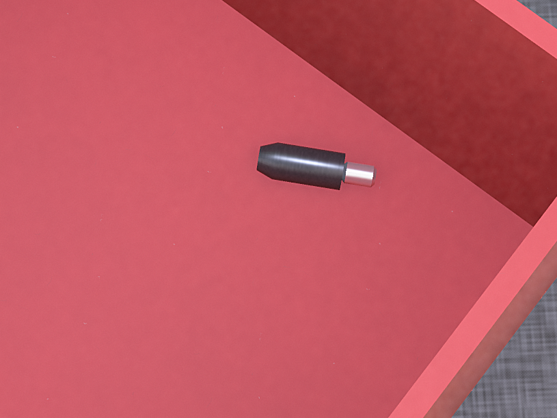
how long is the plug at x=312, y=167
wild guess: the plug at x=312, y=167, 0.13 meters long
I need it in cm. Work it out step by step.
Distance from the camera ≈ 106.5 cm
Edges: (259, 158), (375, 177)
Apparent span = √((375 − 259)² + (177 − 158)²) = 118 px
Focal length ≈ 2560 px
Actual span = distance from the camera × apparent span / focal length = 106.5 × 118 / 2560 = 4.9 cm
